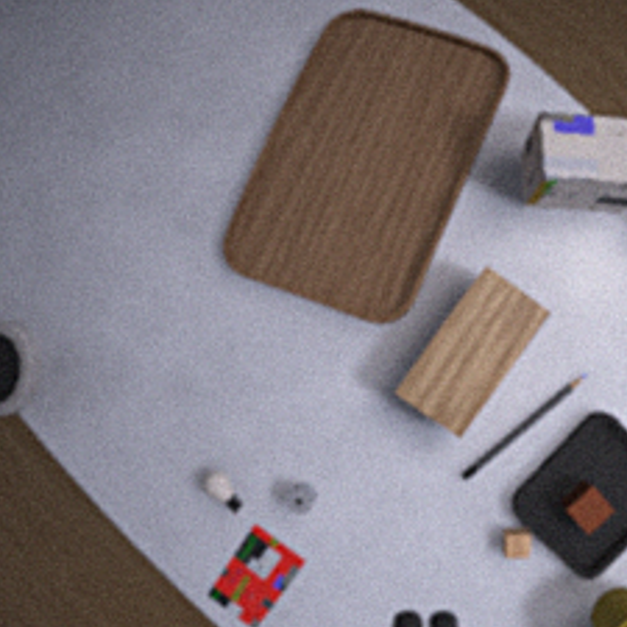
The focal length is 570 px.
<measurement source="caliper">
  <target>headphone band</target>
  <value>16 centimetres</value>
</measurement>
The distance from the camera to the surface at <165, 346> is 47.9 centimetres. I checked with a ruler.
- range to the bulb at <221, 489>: 43.9 centimetres
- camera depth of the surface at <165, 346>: 47.9 centimetres
